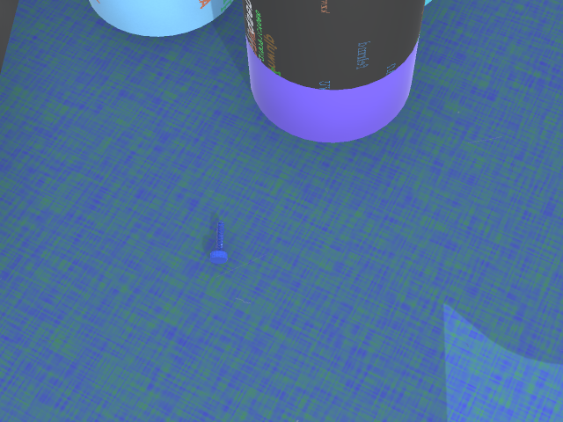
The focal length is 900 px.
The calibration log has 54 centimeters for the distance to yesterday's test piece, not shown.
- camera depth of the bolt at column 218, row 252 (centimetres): 37.1
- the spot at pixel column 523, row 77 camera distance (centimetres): 41.8
